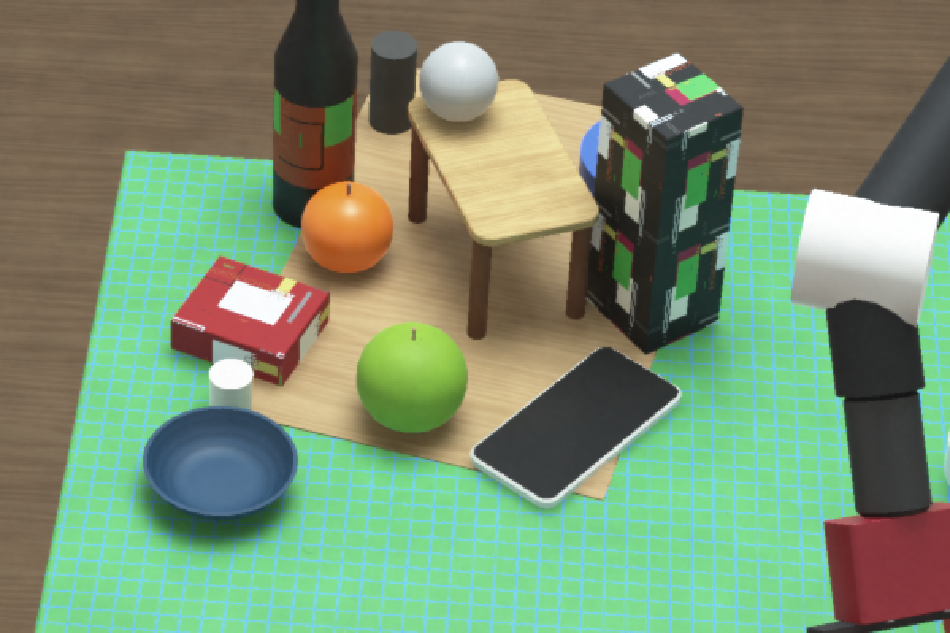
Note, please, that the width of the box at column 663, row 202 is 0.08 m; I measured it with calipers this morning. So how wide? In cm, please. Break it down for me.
Actual size = 8.0 cm, as given
So the width is 8.0 cm.
